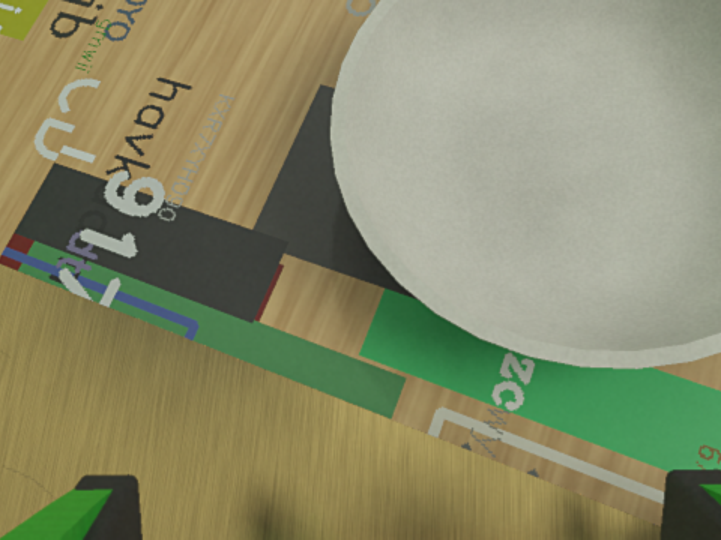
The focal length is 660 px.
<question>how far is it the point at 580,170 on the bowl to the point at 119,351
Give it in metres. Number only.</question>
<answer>0.113</answer>
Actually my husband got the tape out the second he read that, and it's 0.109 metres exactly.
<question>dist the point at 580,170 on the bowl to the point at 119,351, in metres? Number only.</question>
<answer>0.109</answer>
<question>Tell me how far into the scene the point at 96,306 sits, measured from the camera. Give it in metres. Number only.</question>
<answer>0.149</answer>
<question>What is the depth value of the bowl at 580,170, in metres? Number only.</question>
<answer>0.146</answer>
